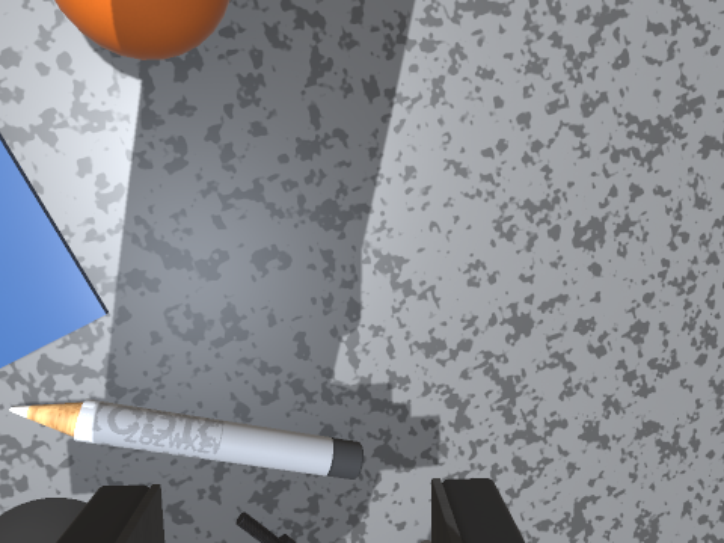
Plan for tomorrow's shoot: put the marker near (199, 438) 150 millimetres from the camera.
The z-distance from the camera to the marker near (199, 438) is 207 millimetres.
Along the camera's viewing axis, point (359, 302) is 230 millimetres out.
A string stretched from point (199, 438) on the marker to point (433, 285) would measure 112 millimetres.
